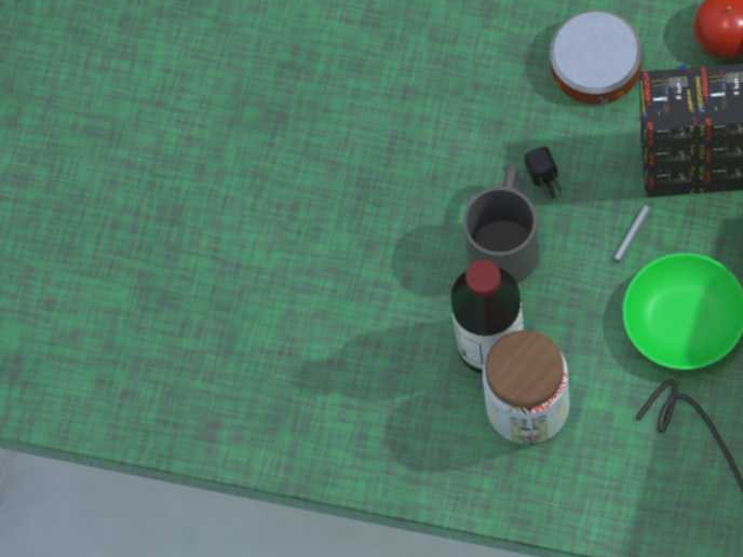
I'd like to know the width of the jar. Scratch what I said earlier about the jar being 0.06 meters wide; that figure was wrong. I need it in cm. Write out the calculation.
Distance from the camera ≈ 380.5 cm
Edge pixels: (484, 389), (567, 384)
Span in the image = √((567 - 484)² + (389 - 384)²) = 83 px
Focal length ≈ 4320 px
Physical span = distance from the camera · span in the image / focal length = 380.5 · 83 / 4320 = 7.3 cm
